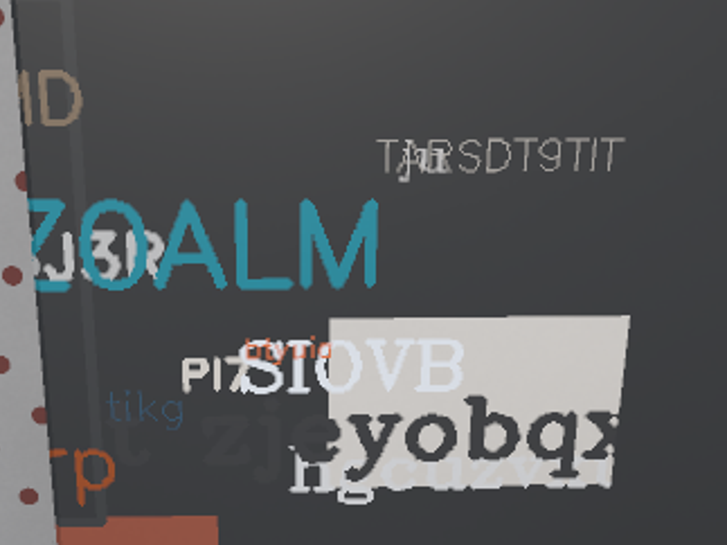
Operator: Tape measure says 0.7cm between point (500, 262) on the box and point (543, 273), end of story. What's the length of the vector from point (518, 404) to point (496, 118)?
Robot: Approx. 4.6cm.
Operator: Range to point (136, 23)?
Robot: Approx. 12.2cm.
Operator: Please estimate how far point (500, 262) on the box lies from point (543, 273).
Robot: 0.7cm.
